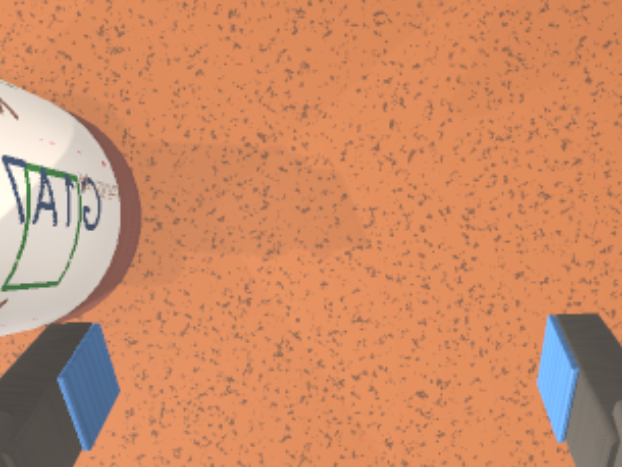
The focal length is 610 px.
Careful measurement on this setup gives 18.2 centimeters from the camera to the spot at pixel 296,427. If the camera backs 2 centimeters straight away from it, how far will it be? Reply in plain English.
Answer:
That would be 20.2 centimeters.
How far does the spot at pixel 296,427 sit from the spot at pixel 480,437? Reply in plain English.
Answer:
Straight line: 5.5 centimeters.
